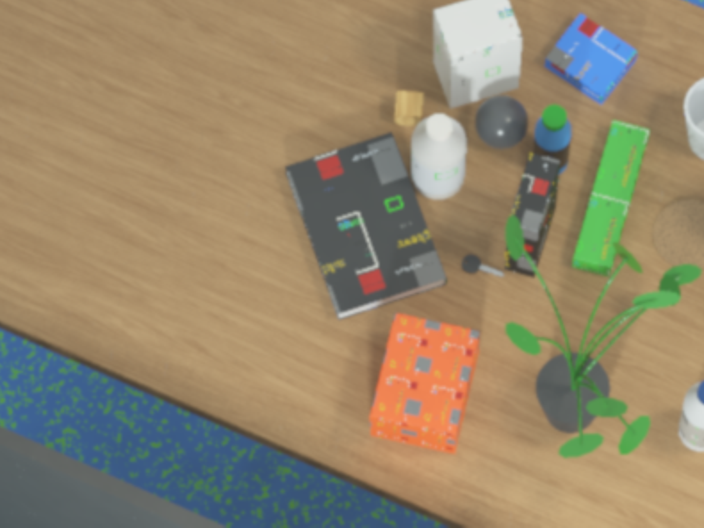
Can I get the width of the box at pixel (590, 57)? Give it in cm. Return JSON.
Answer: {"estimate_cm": 9}
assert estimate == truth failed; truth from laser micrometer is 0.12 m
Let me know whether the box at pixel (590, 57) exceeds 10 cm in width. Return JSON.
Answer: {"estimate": true}
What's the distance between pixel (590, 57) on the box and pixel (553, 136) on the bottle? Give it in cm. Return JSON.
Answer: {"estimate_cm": 23}
